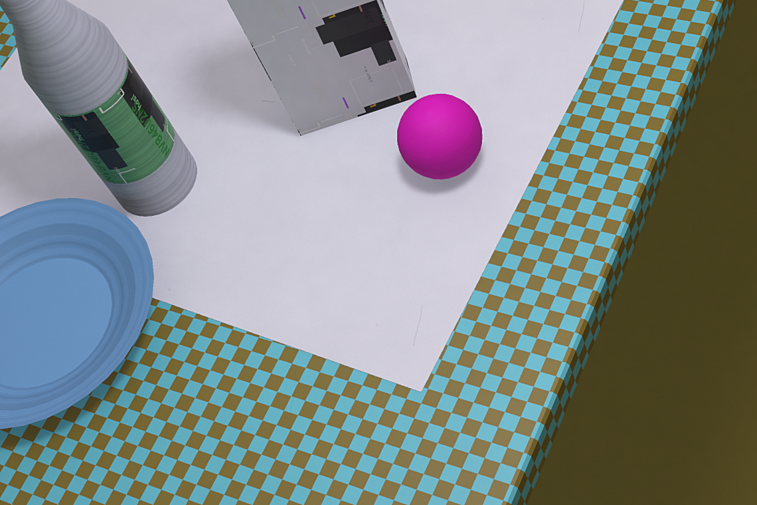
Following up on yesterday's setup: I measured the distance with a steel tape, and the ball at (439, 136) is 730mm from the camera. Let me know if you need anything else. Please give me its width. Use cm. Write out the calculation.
Distance from the camera ≈ 73.0 cm (given)
Edge pixels: (397, 136), (481, 136)
Span in the image = 481 - 397 = 84 px
Focal length ≈ 1390 px
Real span = distance from the camera * span in the image / focal length = 73.0 * 84 / 1390 = 4.4 cm
